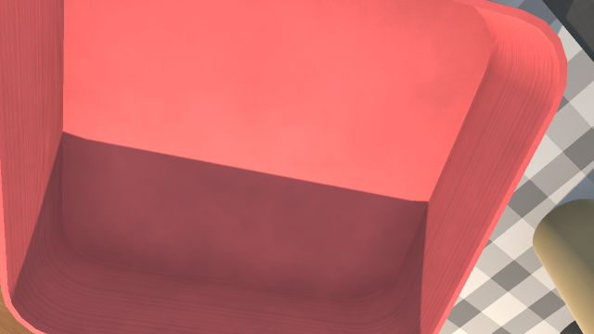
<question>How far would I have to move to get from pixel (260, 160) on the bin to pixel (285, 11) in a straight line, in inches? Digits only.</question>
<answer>3.8</answer>
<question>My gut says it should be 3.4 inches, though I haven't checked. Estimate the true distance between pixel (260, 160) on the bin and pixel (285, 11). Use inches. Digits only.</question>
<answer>3.8</answer>
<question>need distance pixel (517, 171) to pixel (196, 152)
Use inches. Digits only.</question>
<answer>7.6</answer>
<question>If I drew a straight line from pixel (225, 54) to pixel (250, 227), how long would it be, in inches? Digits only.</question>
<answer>5</answer>
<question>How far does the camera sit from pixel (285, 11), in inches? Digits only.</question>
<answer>10.1</answer>
